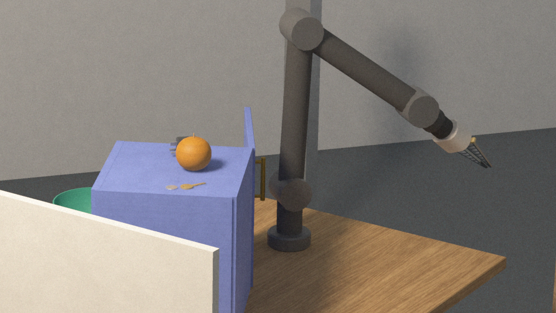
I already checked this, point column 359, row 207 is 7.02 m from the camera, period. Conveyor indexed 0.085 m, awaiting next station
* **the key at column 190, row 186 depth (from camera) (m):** 3.99
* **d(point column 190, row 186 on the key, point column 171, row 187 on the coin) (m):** 0.04
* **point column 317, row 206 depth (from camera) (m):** 7.02
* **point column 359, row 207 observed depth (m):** 7.02
